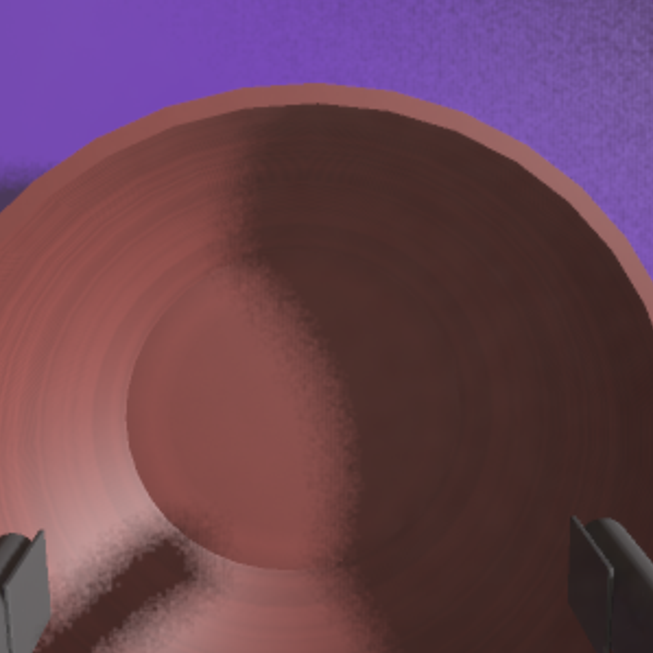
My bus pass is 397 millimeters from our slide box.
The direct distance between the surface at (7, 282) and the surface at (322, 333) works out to 62 millimeters.
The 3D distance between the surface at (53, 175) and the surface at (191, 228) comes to 34 millimeters.
